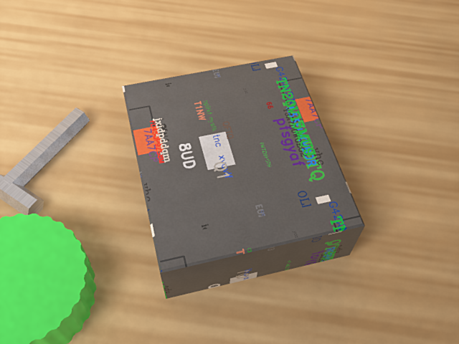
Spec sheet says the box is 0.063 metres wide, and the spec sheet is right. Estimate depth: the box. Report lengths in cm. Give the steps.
Real span = 6.3 cm (your figure)
Endpoints: (143, 192), (332, 152)
Apparent span = √((332 - 143)² + (192 - 152)²) = 193 px
Focal length ≈ 560 px
Distance from the camera = focal length · real span / apparent span = 560 · 6.3 / 193 = 18.3 cm
